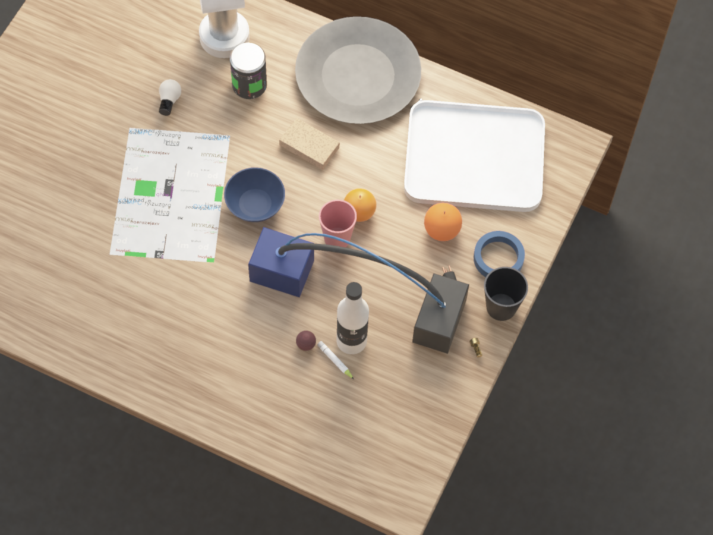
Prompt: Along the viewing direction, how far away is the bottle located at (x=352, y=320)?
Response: Roughly 319 cm.

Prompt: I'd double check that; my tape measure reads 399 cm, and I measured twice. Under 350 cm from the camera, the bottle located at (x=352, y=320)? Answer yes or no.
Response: No.

